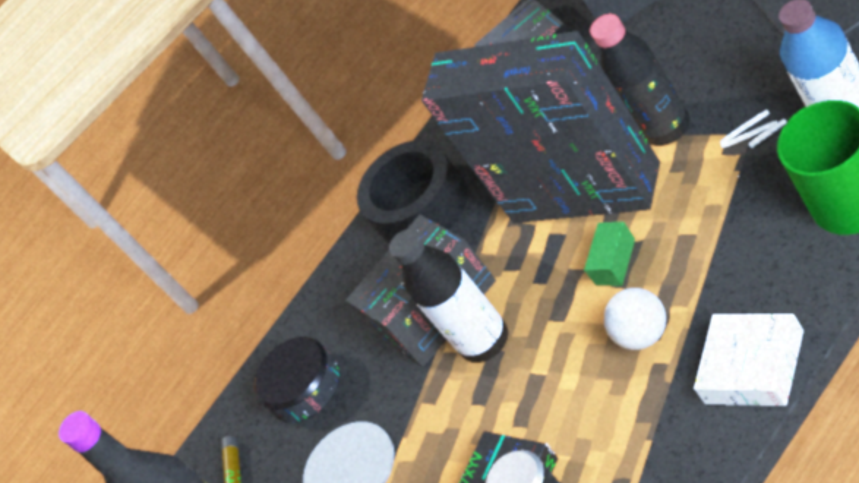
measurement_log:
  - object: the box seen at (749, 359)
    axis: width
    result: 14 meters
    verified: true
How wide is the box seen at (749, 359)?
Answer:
14 meters can't be right. It looks like about 0.08 meters.
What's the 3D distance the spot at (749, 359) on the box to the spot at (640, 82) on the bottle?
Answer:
~0.32 meters
